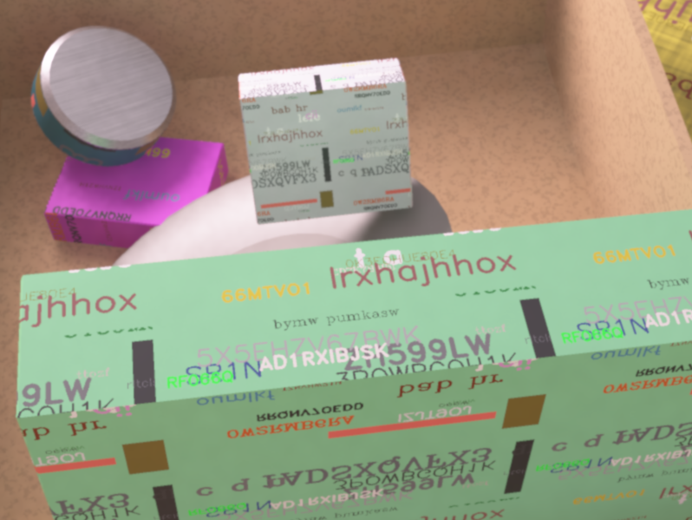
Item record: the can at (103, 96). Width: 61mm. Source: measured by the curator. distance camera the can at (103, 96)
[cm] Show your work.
True span ≈ 6.1 cm, as given
Opposite edges: (40, 65), (166, 128)
Span in the image = √((166 − 40)² + (128 − 65)²) = 141 px
Focal length ≈ 1220 px
Depth = focal length × true span ÷ span in the image = 1220 × 6.1 ÷ 141 = 52.8 cm
